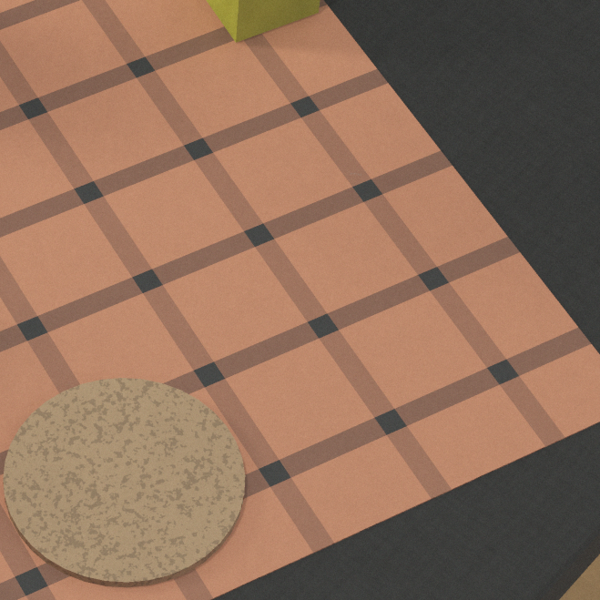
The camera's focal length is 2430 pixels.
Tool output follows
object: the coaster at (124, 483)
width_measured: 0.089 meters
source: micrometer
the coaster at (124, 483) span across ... 0.089 meters
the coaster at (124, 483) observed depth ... 0.899 meters
